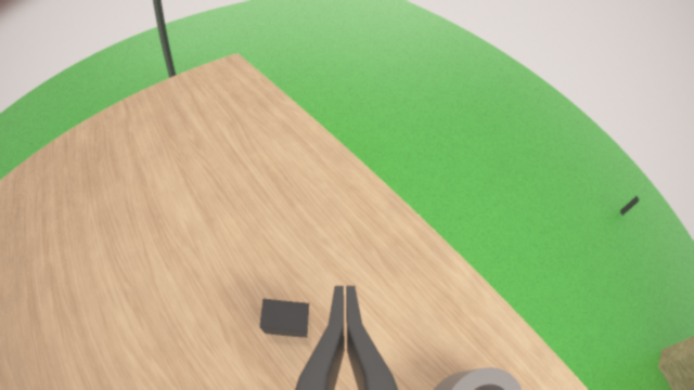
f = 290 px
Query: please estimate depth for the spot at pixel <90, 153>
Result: 39.9 cm
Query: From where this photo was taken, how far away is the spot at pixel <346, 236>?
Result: 38.6 cm
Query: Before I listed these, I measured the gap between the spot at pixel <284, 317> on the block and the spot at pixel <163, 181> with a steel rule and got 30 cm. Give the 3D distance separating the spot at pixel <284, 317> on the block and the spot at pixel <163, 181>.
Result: 30 cm
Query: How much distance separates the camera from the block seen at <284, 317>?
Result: 26.9 cm
